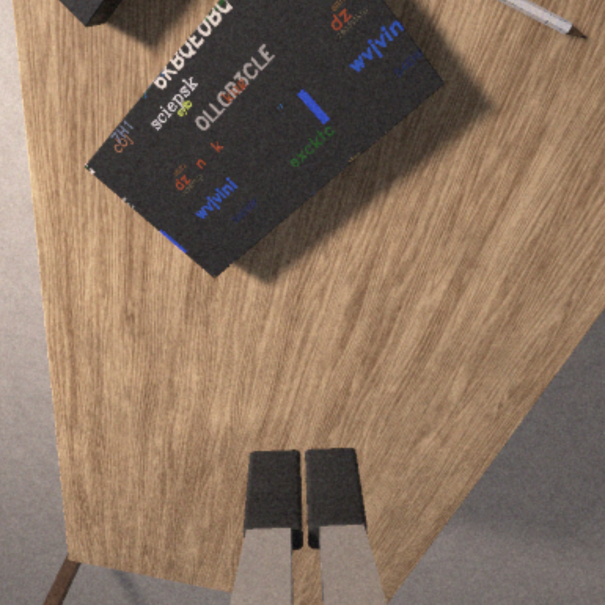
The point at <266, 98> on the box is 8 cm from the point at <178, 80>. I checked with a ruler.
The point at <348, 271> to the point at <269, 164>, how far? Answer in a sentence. The vector from the point at <348, 271> to the point at <269, 164> has a length of 17.3 cm.
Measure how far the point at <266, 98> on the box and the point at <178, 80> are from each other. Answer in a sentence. The 3D distance between the point at <266, 98> on the box and the point at <178, 80> comes to 8 cm.
